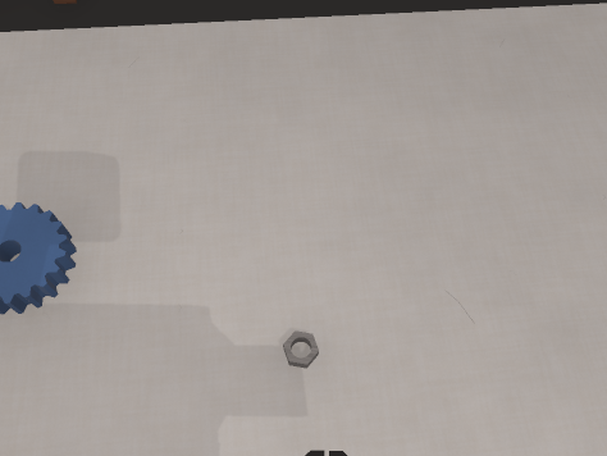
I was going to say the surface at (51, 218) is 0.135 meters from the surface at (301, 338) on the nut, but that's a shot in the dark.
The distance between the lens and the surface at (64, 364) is 0.236 meters.
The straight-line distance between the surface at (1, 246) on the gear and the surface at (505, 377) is 0.218 meters.
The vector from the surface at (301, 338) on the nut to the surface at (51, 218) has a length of 0.12 meters.
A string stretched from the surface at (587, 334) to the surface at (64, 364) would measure 0.219 meters.
